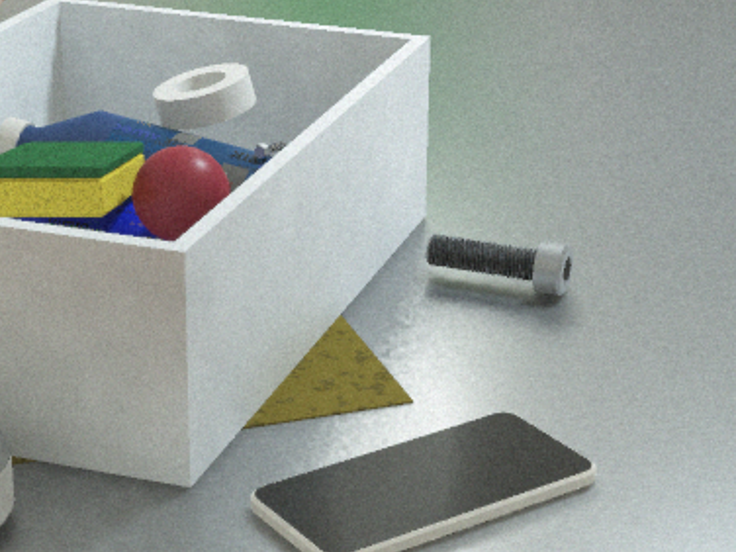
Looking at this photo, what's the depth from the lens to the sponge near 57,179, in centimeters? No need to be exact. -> 96
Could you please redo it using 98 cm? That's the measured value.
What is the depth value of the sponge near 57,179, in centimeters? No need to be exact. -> 98
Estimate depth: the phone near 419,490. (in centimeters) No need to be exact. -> 90
